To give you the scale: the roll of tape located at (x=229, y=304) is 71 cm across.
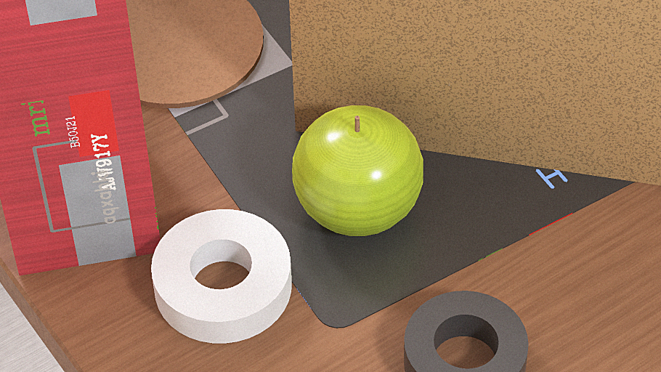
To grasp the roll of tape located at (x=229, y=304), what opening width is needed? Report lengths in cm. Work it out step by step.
71 cm can't be right, so I'll go by the picture.
Distance ≈ 90.0 cm
Endpoints: (153, 286), (290, 266)
Span in pixels = sqrt((290 - 153)^2 + (286 - 266)^2) = 138 px
Focal length ≈ 1760 px
Physical span = distance * span in pixels / focal length = 90.0 * 138 / 1760 = 7.1 cm
